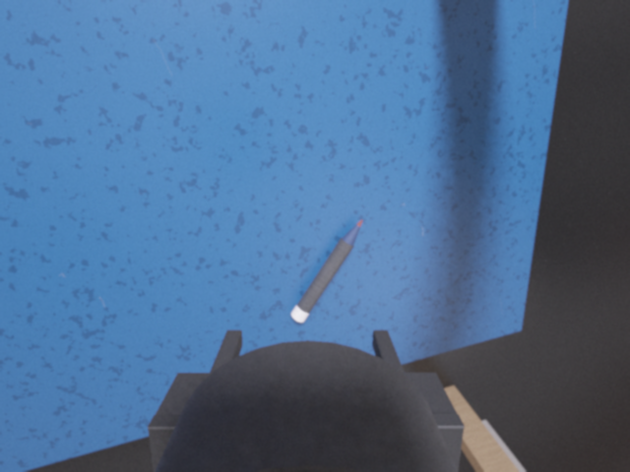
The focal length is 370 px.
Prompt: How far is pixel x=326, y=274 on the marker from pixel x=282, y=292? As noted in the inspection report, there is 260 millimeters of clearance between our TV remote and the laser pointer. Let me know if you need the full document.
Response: 59 millimeters

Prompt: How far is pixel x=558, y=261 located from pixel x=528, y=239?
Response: 1513 millimeters

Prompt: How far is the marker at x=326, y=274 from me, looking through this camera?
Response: 427 millimeters

